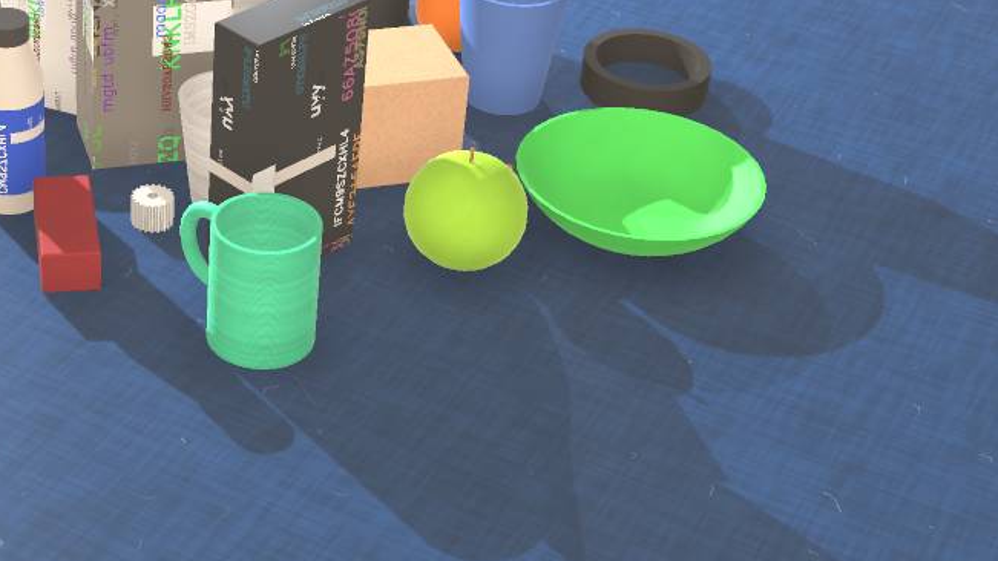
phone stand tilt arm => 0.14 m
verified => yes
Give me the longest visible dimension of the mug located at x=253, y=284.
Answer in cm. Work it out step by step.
Distance from the camera ≈ 132.7 cm
Opposite edges: (251, 193), (251, 367)
Apparent size = 367 - 193 = 174 px
Focal length ≈ 2210 px
Actual size = distance from the camera × apparent size / focal length = 132.7 × 174 / 2210 = 10.4 cm
